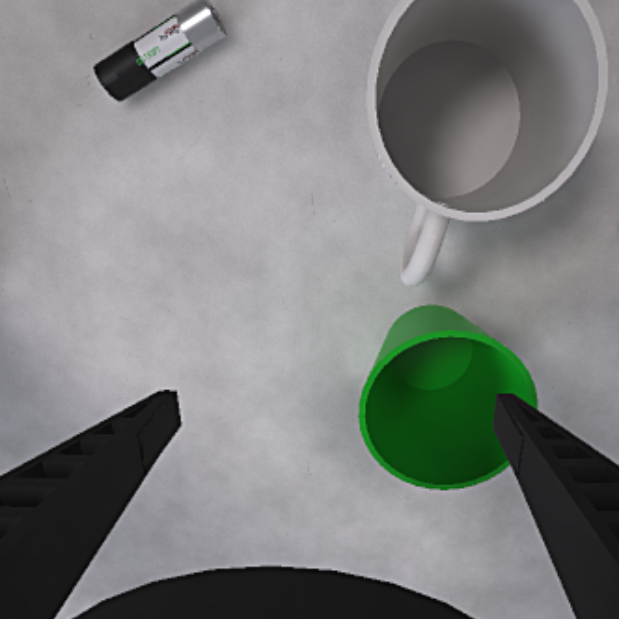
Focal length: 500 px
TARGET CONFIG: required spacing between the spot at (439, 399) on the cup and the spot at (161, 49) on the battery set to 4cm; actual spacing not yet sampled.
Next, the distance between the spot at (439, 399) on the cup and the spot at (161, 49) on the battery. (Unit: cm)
23cm.
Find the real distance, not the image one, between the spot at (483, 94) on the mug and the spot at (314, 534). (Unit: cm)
30cm.
